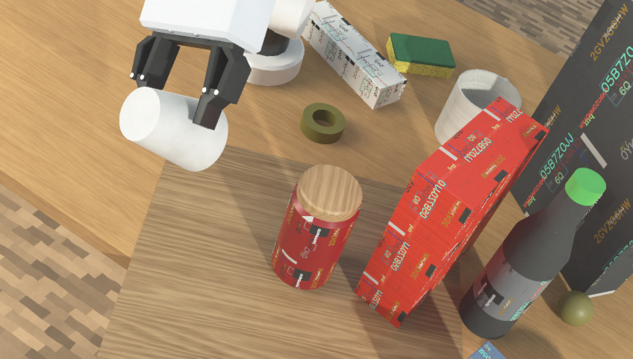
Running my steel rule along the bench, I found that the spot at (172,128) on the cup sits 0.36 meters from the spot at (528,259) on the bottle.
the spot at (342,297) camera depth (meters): 0.78
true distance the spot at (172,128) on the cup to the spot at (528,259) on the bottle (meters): 0.36
